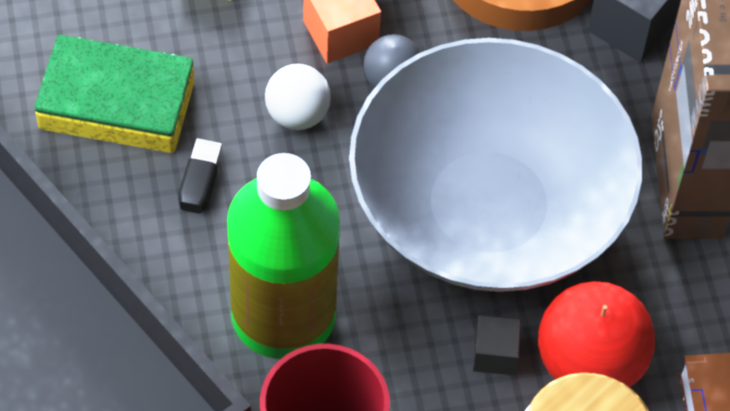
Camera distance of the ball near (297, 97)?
1.46 m.
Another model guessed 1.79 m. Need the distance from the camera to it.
Estimated at 1.46 m.
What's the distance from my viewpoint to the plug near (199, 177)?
Maybe 1.45 m.
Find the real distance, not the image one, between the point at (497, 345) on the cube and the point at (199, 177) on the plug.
Roughly 0.22 m in a straight line.
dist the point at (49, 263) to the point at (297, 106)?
They're about 0.19 m apart.
